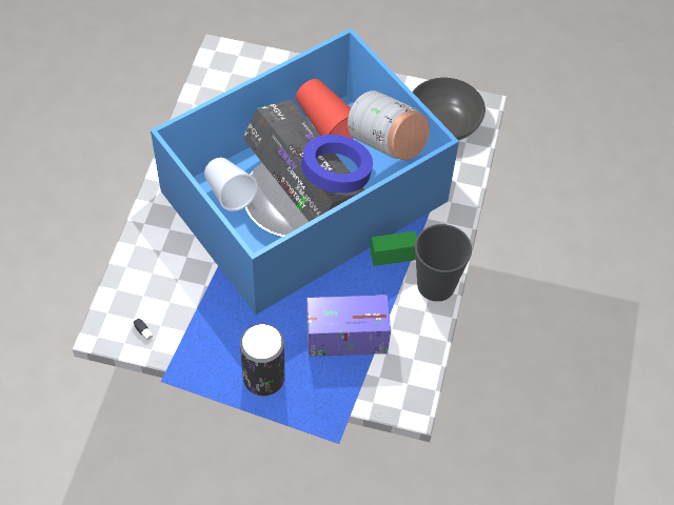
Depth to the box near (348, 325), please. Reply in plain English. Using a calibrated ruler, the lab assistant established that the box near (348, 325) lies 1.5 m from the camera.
Using the given value, 1.5 m.
